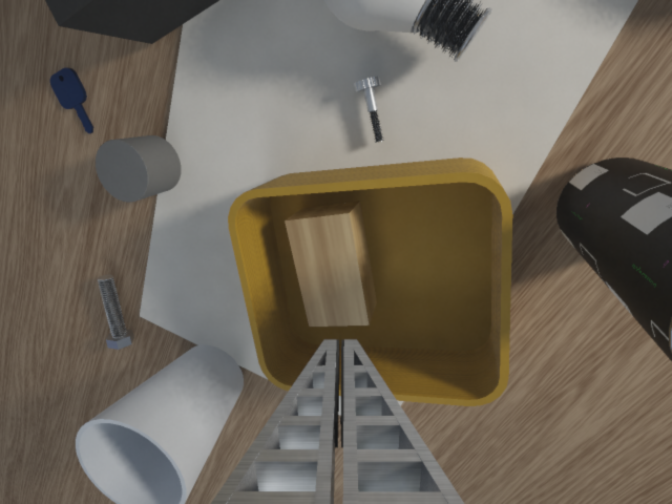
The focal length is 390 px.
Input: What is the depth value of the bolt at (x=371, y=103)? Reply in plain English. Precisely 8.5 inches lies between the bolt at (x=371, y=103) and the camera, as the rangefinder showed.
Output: It's 8.5 inches, as stated.
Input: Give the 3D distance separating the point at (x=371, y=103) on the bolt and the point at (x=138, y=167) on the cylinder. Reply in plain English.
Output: It comes to 5.8 inches.
